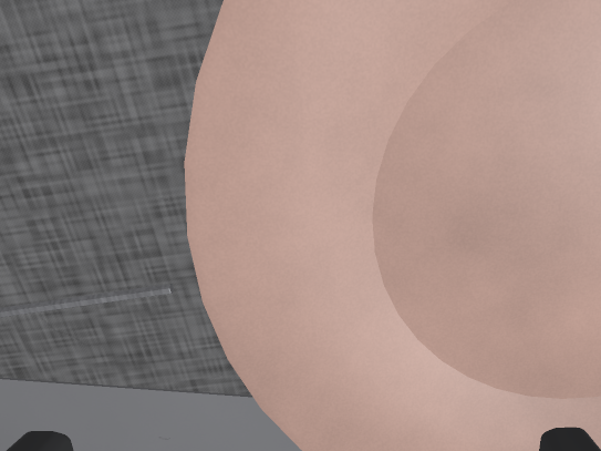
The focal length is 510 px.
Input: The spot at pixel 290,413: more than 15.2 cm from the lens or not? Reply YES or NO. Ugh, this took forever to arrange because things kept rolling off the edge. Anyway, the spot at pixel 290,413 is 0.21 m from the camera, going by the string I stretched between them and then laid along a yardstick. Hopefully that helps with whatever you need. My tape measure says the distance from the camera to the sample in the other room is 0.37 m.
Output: YES
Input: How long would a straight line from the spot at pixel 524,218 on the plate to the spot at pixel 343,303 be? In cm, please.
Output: 7.8 cm
